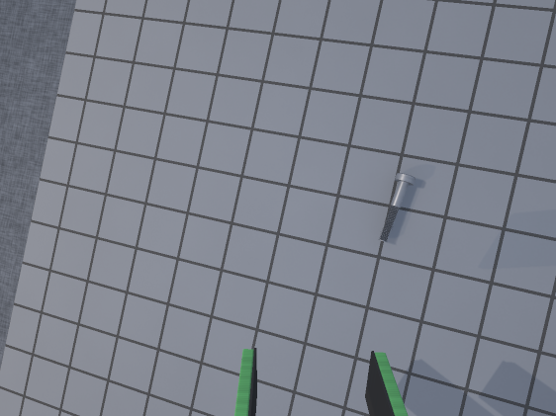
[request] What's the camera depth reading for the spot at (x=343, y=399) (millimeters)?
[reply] 153 millimetres
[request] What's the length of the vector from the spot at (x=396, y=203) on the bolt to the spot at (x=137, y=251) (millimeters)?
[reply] 119 millimetres
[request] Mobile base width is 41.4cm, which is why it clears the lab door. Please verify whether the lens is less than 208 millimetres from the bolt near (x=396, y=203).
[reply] yes
